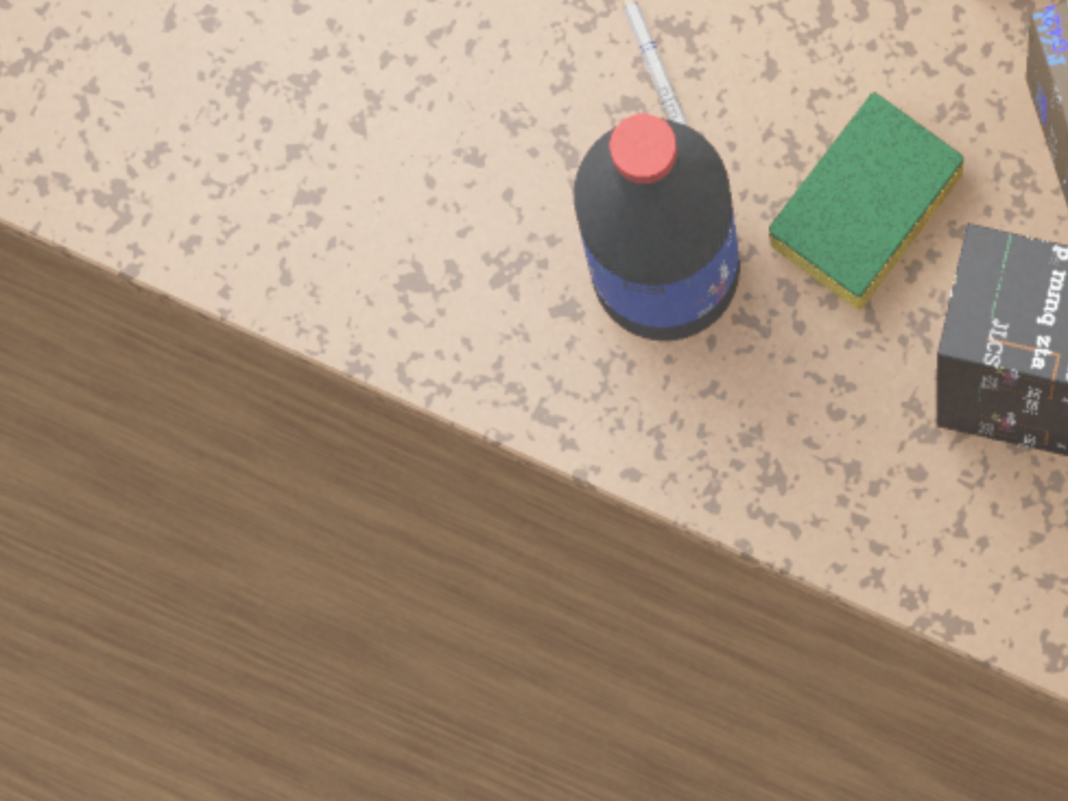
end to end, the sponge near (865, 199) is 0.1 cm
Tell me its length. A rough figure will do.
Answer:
It looks closer to 0.1m, so I'd double-check that 0.1 cm.
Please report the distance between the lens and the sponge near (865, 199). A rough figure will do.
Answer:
3.5m
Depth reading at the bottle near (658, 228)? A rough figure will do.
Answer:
3.3m
